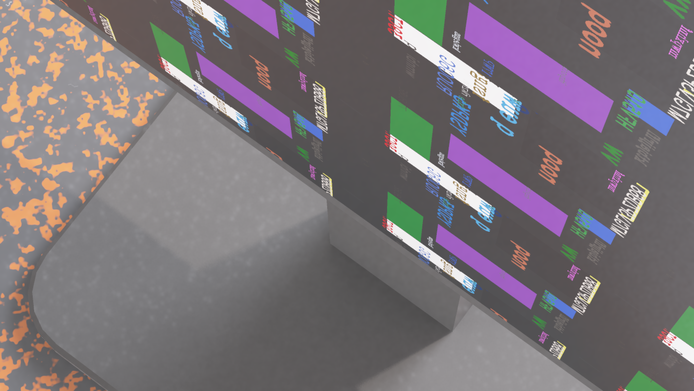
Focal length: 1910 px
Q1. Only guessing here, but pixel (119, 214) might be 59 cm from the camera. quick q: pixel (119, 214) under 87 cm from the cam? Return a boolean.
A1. True

